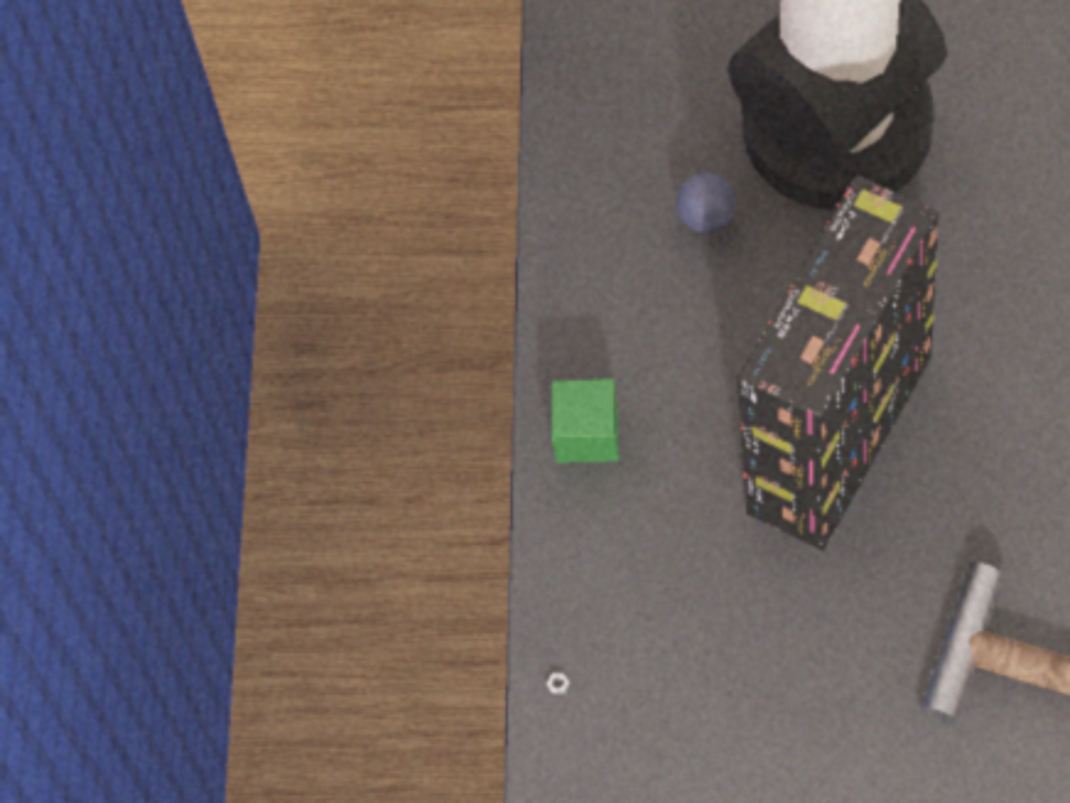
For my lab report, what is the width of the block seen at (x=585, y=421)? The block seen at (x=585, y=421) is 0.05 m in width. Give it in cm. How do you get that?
Physical span = 5.0 cm (from the question)
There's nothing to calculate: the width is 5.0 cm.
